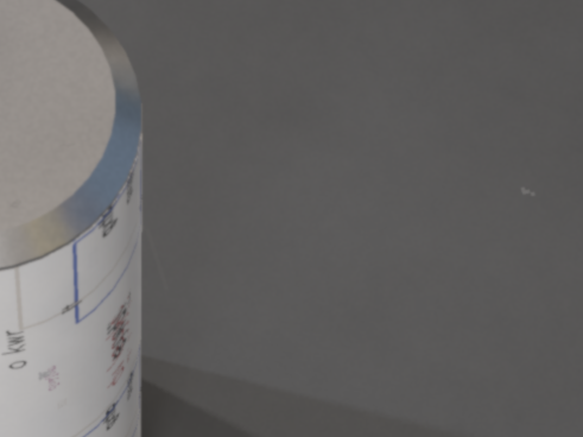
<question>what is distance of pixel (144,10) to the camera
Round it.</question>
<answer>About 65 cm.</answer>
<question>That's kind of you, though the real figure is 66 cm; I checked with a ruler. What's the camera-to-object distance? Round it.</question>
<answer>66 cm.</answer>
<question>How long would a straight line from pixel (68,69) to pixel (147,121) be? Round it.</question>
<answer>About 15 cm.</answer>
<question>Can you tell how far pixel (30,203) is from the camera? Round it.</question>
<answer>About 49 cm.</answer>
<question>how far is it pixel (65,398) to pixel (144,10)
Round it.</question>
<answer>About 14 cm.</answer>
